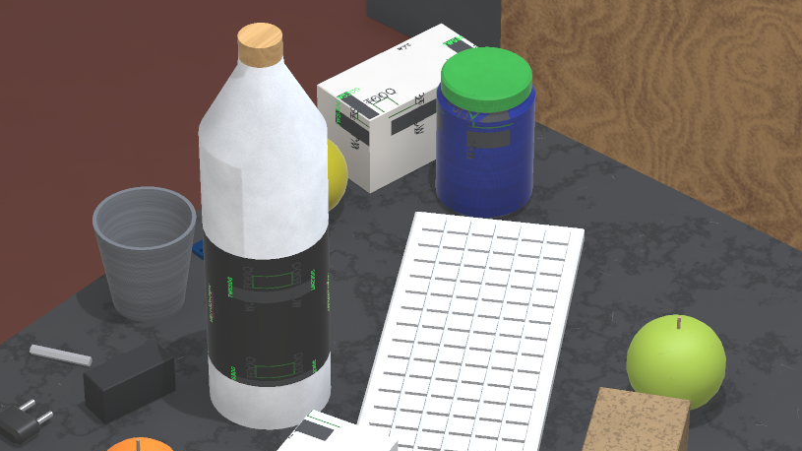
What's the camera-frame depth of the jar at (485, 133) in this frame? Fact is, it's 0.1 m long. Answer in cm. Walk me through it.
Actual size = 10.0 cm (your figure)
Opposite edges: (485, 47), (485, 218)
Apparent size = 218 - 47 = 171 px
Focal length ≈ 3530 px
Depth = focal length · actual size / apparent size = 3530 · 10.0 / 171 = 206.4 cm
